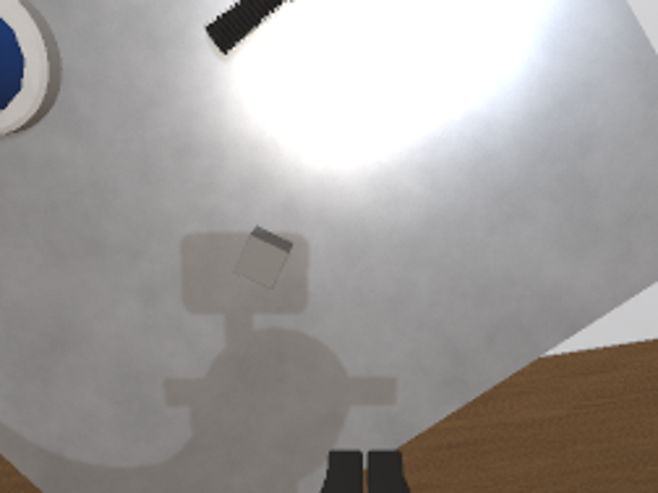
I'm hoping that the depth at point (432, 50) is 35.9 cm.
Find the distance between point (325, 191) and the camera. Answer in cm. Around 38.7 cm.
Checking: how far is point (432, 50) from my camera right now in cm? I'd say 36.3 cm.
